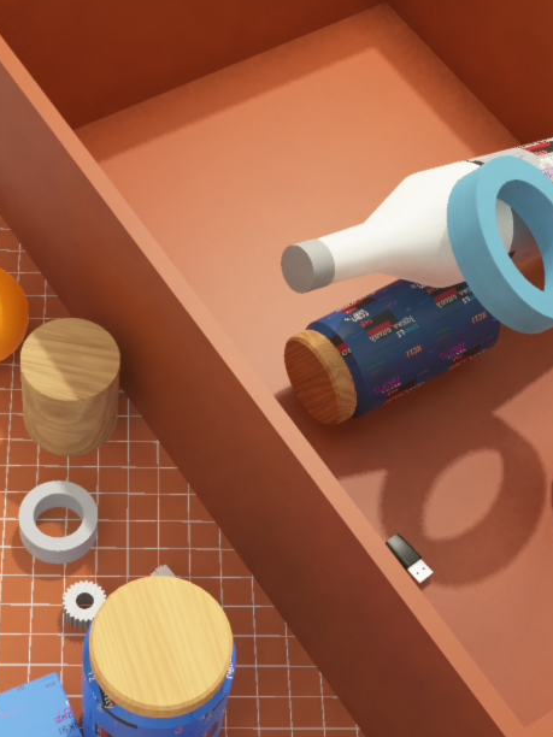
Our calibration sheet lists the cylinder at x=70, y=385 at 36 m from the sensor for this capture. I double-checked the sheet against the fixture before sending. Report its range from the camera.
It looks closer to 35.7 inches, so I'd double-check that 36 m.
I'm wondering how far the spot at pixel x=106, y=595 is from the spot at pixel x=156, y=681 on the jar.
6.6 inches
